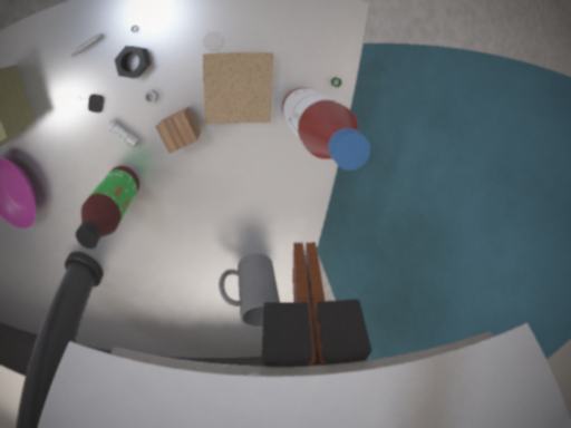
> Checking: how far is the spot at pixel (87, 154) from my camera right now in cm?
Maybe 28.4 cm.
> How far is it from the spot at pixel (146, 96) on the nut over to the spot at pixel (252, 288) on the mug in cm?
About 31.6 cm, straight-line.
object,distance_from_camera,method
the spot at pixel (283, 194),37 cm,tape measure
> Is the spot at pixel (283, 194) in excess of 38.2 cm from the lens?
no
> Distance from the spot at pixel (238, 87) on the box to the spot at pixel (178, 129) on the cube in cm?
8.1 cm
